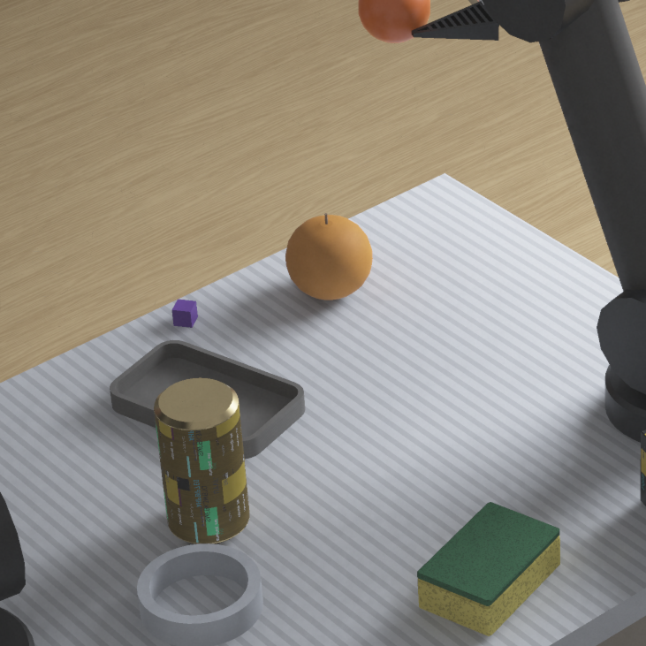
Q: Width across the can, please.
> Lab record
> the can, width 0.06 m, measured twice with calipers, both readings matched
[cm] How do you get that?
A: True size = 6.0 cm (as stated)
Answer: 6.0 cm
